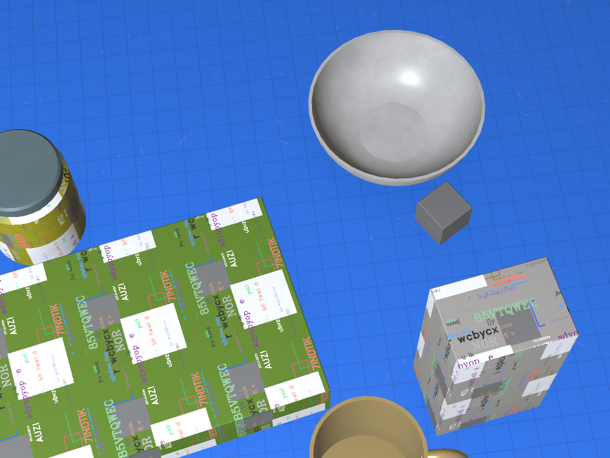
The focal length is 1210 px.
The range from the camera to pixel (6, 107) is 1.154 m.
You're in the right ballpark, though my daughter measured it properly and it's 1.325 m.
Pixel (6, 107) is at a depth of 1.325 m.
